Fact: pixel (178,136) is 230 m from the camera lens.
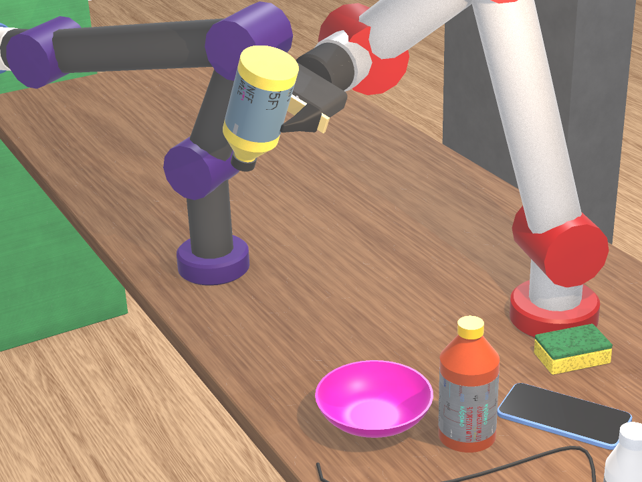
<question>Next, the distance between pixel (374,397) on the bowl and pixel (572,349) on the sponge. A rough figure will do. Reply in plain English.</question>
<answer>That's roughly 27 cm.</answer>
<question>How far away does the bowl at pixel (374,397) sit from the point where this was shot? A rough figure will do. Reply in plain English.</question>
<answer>The camera is 149 cm from the bowl at pixel (374,397).</answer>
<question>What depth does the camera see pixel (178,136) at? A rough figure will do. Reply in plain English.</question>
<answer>That 230 m doesn't fit this picture. I'd estimate 226 cm.</answer>
